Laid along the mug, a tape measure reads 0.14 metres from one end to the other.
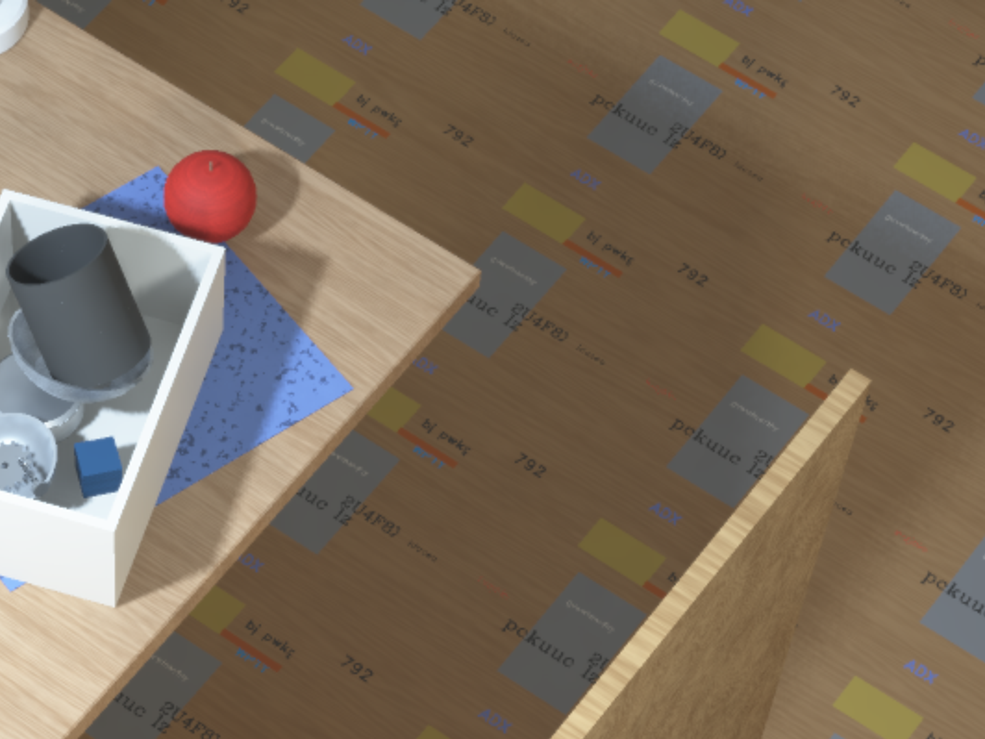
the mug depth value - 2.97 metres
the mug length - 0.14 metres
